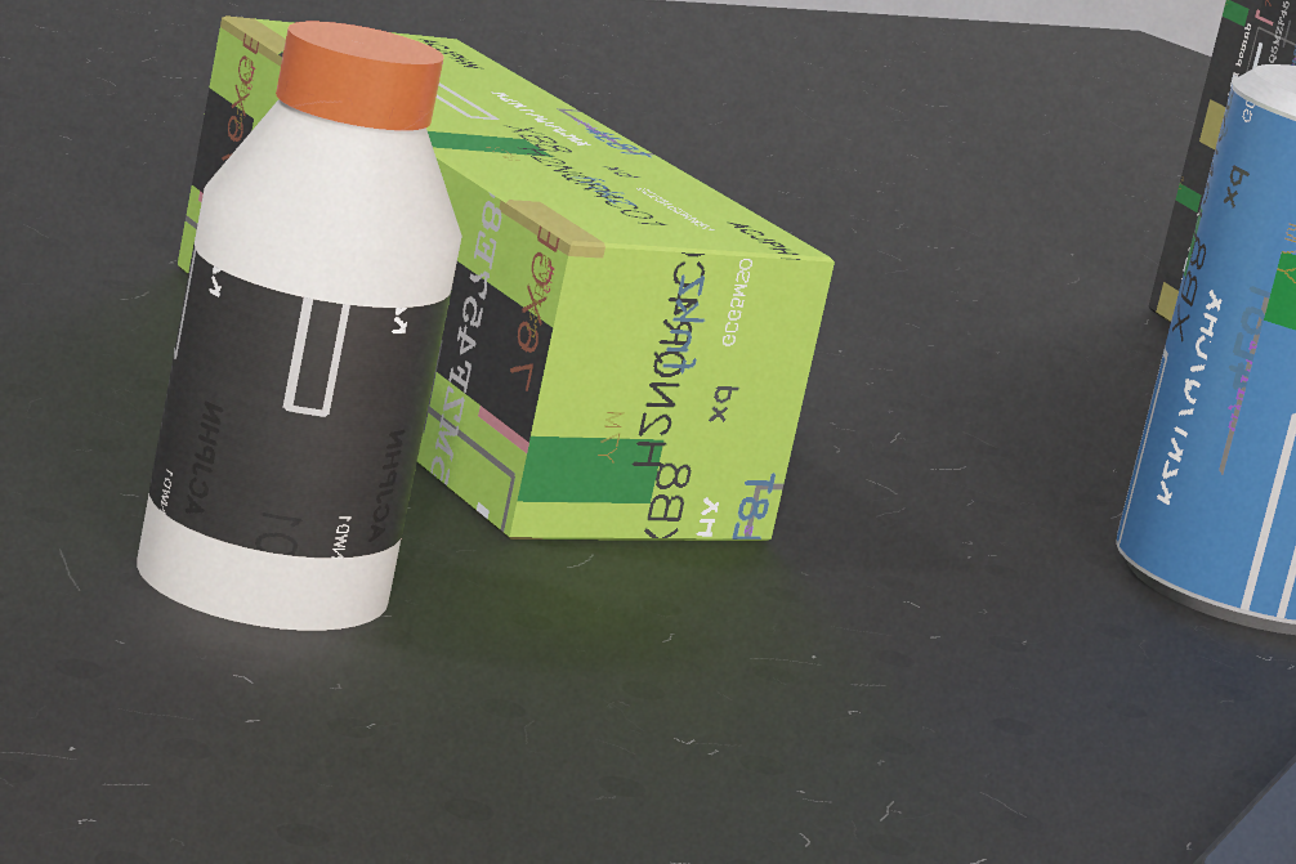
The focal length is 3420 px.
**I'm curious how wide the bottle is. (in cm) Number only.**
4.9

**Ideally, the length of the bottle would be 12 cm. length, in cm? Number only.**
11.6

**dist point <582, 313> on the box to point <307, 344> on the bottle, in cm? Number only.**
9.7

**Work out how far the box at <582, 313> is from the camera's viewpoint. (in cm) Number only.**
72.6

